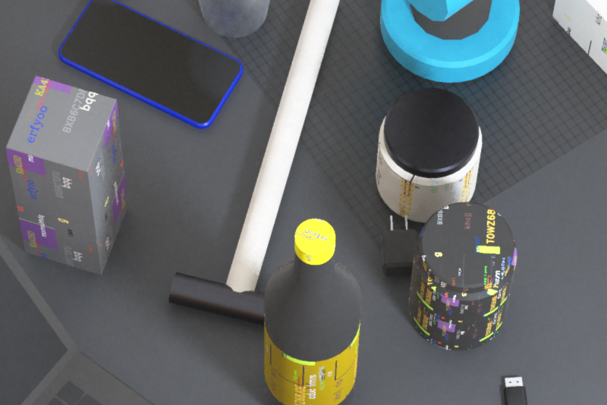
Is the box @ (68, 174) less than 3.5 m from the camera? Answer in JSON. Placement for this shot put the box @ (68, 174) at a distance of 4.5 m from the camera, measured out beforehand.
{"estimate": false}
